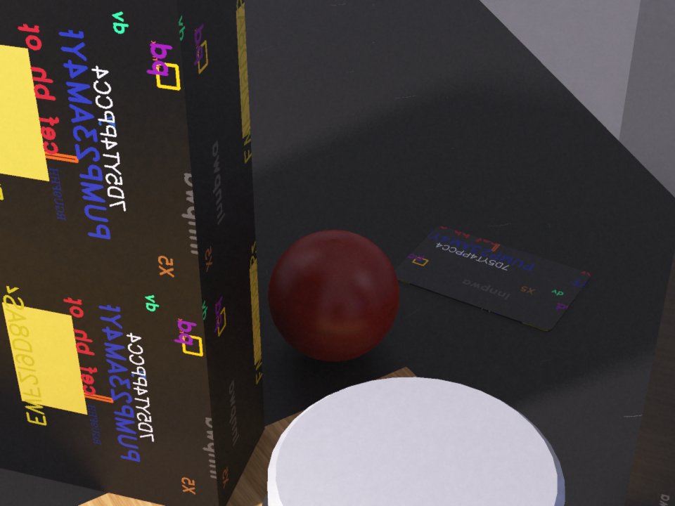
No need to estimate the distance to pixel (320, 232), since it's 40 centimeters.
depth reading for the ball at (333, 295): 38 centimeters
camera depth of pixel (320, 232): 40 centimeters
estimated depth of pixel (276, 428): 38 centimeters
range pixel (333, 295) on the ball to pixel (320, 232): 3 centimeters
